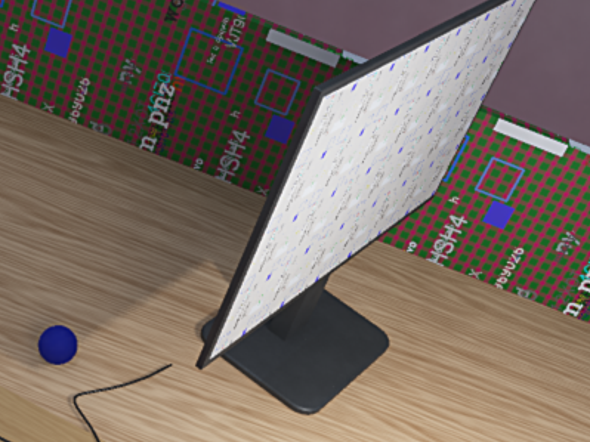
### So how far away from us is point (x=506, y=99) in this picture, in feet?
around 13.4 feet

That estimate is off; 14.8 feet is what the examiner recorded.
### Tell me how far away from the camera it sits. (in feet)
14.8 feet

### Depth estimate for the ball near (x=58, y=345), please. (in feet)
around 5 feet

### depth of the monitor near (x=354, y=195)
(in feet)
around 5.1 feet

